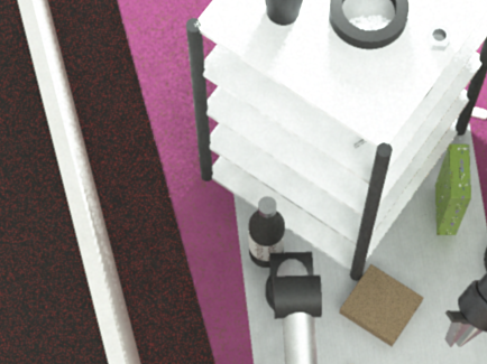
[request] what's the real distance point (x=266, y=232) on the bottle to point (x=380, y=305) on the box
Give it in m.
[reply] 0.25 metres.
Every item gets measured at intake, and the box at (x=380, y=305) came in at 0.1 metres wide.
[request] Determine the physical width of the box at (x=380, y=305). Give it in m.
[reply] 0.1 metres.
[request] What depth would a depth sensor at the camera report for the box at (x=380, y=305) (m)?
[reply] 2.23 metres.
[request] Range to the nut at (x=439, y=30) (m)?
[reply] 1.81 metres.
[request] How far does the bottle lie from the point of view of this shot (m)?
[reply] 2.12 metres.
